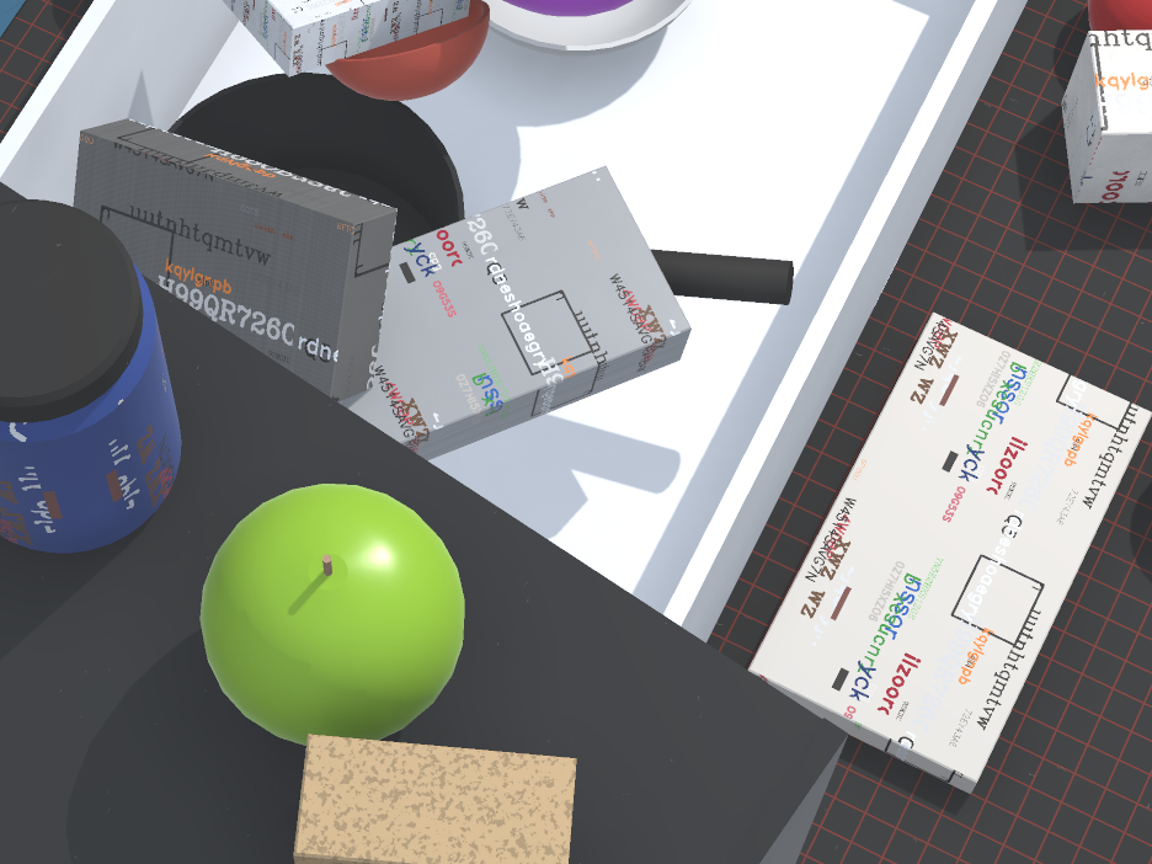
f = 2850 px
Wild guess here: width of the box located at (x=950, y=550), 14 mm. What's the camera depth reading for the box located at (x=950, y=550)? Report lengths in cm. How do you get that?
True size ≈ 12.4 cm
Endpoints: (838, 496), (1061, 603)
Apparent size = √((1061 − 838)² + (603 − 496)²) = 247 px
Depth = focal length × true size / apparent size = 2850 × 12.4 / 247 = 143.1 cm
